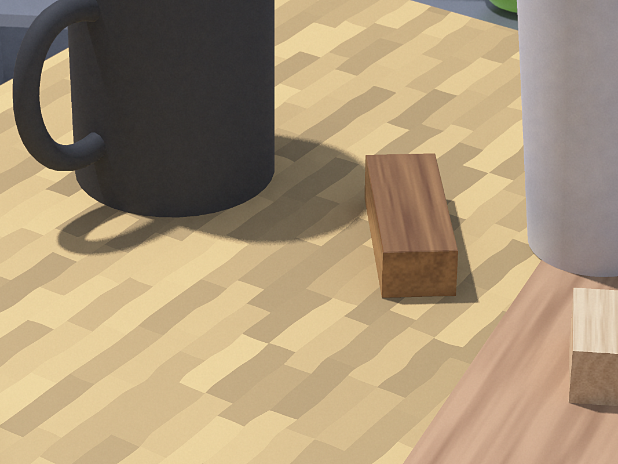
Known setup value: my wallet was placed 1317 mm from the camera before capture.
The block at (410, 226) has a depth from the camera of 806 mm.
